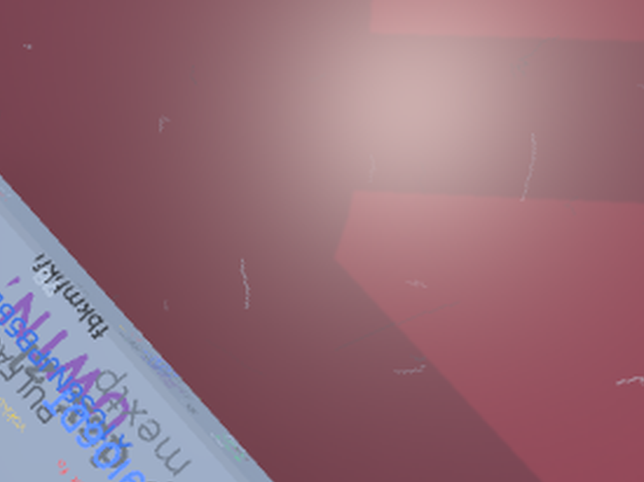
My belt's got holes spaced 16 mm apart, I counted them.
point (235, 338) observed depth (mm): 144
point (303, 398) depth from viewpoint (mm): 143
